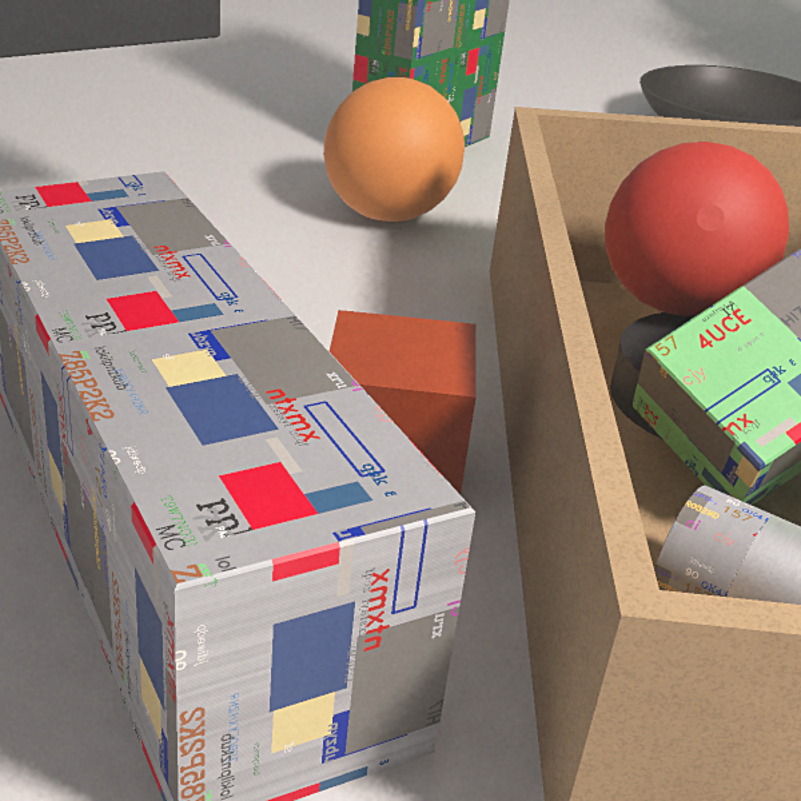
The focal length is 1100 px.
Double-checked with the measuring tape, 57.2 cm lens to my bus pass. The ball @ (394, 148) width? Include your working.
Distance from the camera ~ 50.7 cm
Edge pixels: (323, 149), (463, 149)
Size in pixels = 463 - 323 = 140 px
Real size = distance from the camera * size in pixels / focal length = 50.7 * 140 / 1100 = 6.5 cm
